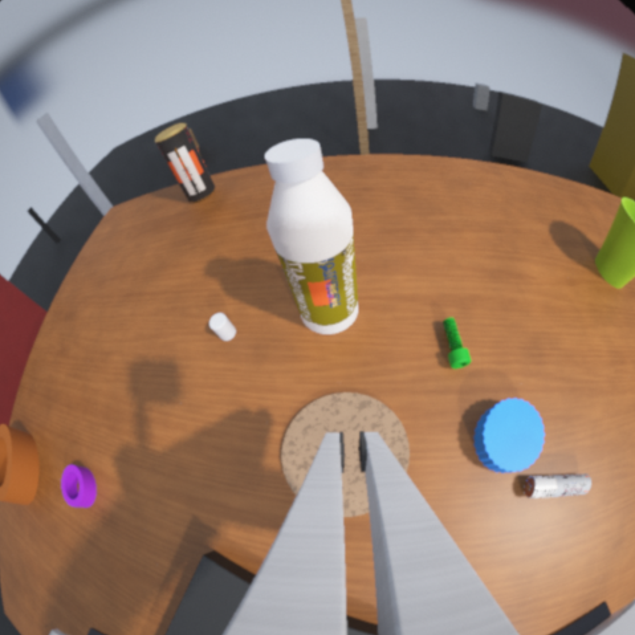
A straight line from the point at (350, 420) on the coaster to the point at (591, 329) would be 286 mm long.
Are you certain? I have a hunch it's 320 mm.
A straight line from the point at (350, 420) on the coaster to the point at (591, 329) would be 286 mm long.
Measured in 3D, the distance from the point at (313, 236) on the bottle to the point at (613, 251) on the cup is 370 mm.
